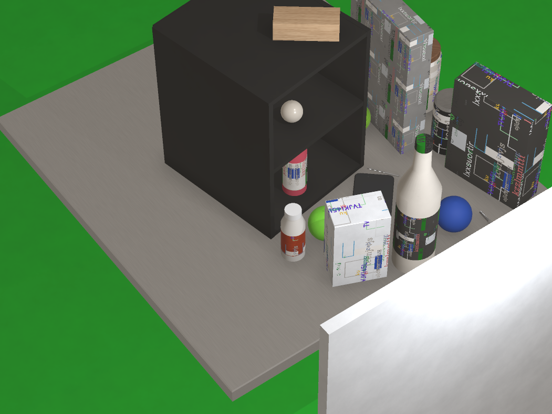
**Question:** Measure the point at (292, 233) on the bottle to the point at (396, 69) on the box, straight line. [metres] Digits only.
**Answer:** 0.37

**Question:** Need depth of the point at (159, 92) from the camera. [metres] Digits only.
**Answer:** 2.6

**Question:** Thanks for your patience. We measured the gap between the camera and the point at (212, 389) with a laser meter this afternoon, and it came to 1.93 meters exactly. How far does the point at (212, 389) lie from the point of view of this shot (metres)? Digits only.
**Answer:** 1.93

